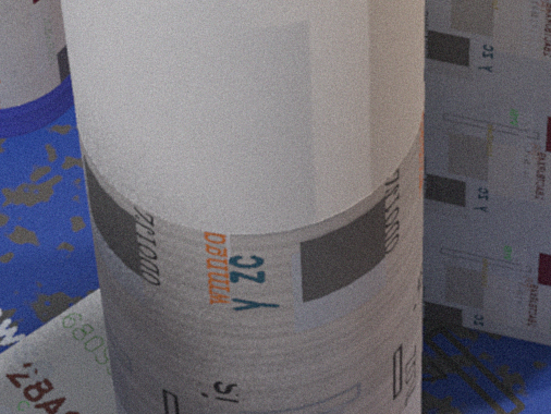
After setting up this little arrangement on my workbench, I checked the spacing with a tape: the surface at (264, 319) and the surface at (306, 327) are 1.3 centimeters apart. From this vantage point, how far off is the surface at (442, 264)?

91.5 centimeters

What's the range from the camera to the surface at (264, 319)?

79.6 centimeters

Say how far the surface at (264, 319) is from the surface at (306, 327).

1.3 centimeters

